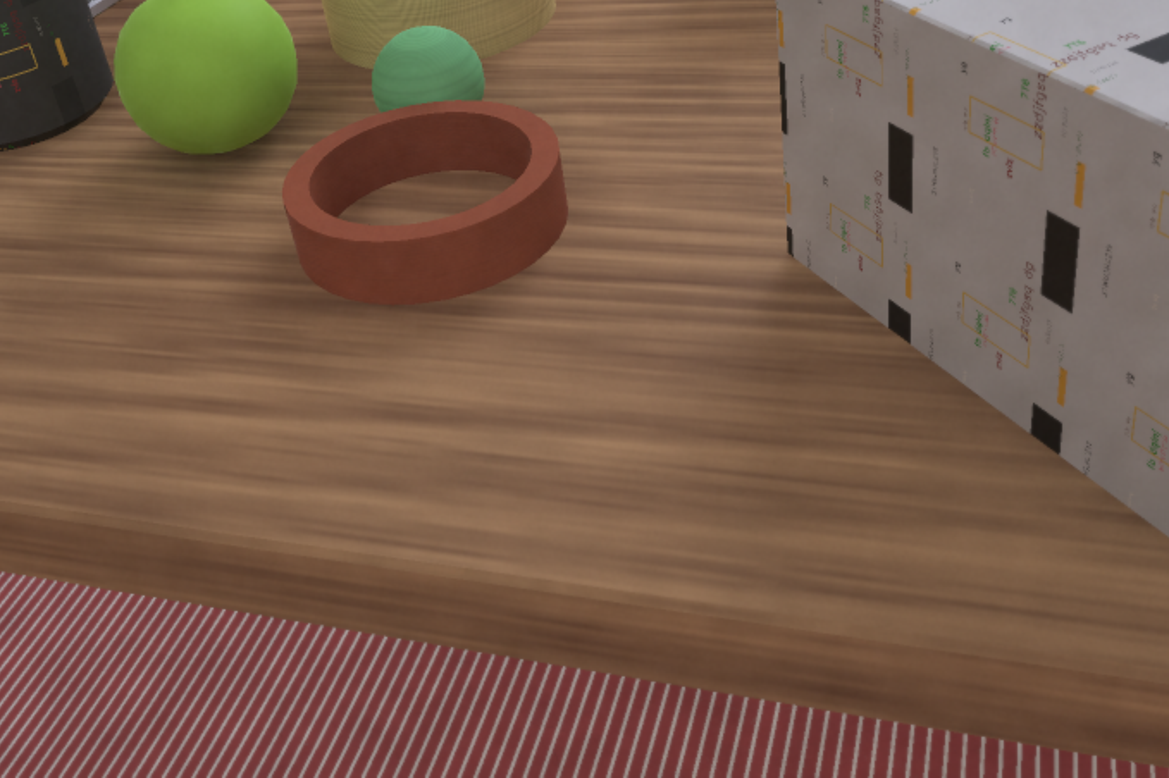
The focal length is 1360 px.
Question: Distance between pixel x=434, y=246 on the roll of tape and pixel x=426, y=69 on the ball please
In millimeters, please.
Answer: 101

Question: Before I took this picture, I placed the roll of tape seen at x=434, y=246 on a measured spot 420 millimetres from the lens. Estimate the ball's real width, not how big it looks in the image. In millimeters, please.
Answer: 39

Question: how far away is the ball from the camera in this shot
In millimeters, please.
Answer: 496

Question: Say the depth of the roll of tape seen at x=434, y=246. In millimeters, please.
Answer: 420

